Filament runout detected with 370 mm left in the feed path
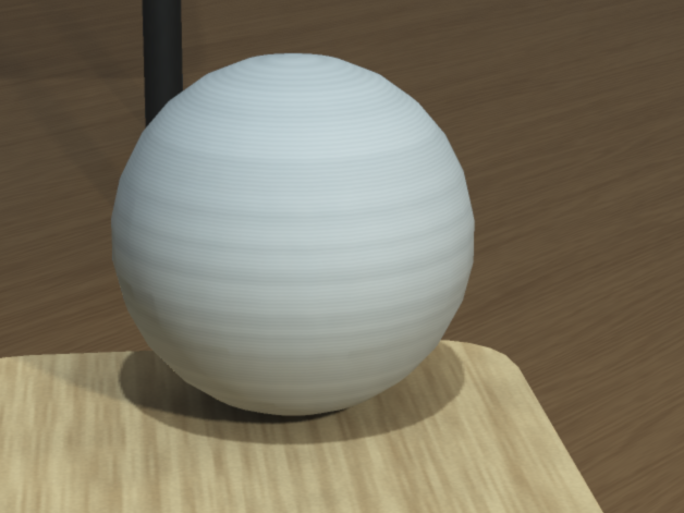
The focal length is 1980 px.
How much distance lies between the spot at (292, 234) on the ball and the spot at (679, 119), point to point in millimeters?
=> Looks like 1622 mm.
